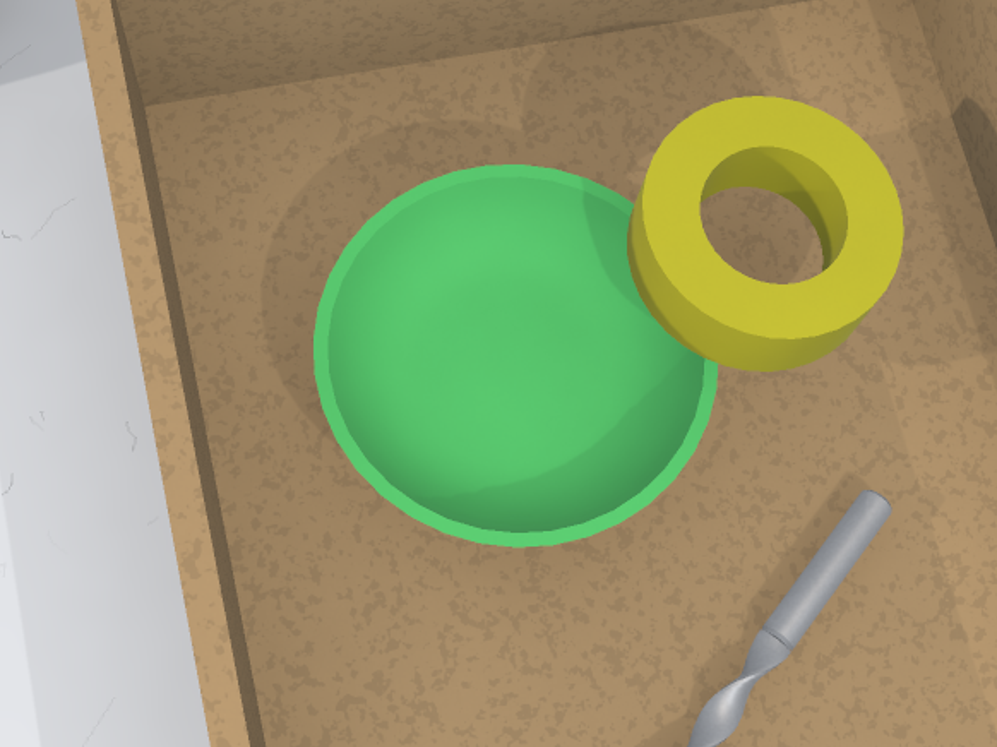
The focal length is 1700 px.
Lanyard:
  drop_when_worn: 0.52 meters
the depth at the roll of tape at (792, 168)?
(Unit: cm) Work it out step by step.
Actual size ≈ 5.5 cm
Endpoints: (658, 150), (864, 314)
Size in pixels = √((864 − 658)² + (314 − 150)²) = 263 px
Depth = focal length × actual size / size in pixels = 1700 × 5.5 / 263 = 35.6 cm
